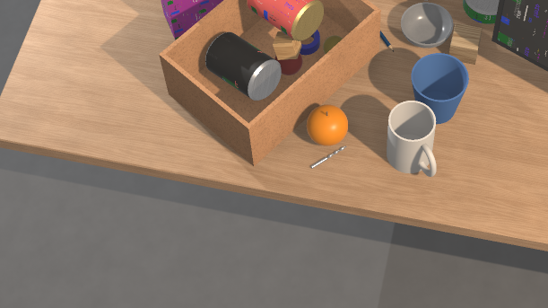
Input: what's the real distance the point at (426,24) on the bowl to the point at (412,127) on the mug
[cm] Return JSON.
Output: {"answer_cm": 22}
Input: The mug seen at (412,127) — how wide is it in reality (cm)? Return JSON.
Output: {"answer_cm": 7}
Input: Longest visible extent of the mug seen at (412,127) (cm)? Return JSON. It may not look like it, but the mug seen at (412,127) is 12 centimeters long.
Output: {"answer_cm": 12}
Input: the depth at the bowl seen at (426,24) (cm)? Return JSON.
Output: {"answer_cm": 206}
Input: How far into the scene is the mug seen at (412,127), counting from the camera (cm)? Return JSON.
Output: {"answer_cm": 193}
